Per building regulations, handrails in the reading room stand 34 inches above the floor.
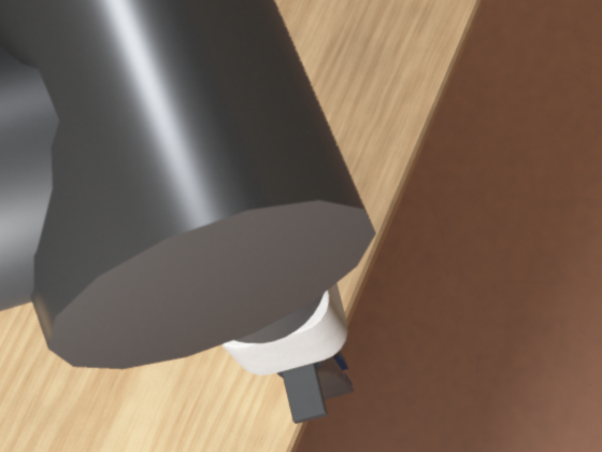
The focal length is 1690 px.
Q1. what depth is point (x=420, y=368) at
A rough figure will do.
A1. around 63 inches

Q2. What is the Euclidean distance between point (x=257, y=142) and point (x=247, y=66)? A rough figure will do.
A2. around 1 inch

